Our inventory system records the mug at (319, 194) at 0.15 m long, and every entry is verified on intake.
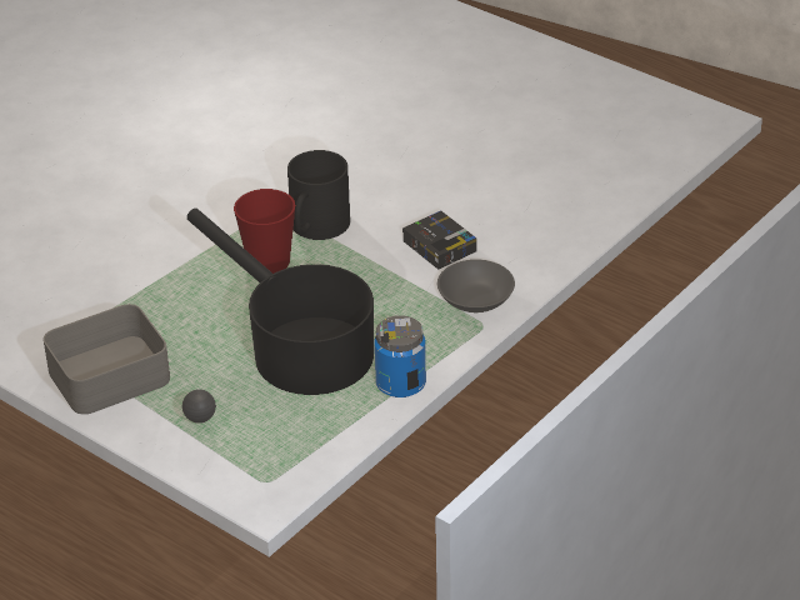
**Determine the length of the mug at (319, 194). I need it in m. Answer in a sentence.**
The overall length of the mug at (319, 194) works out to 0.15 m.

